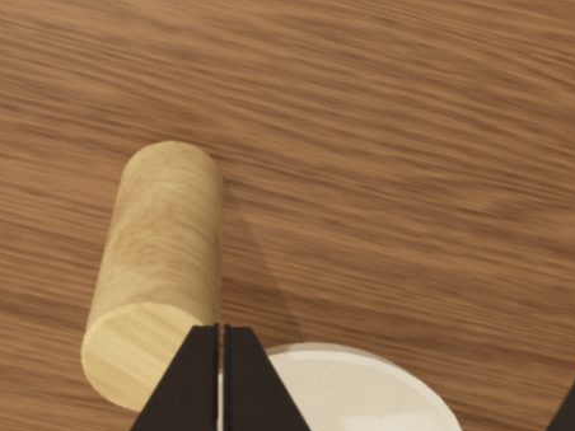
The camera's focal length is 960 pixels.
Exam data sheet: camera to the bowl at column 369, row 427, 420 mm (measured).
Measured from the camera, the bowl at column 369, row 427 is 420 mm away.
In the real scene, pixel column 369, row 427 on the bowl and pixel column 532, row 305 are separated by 87 mm, point to point.
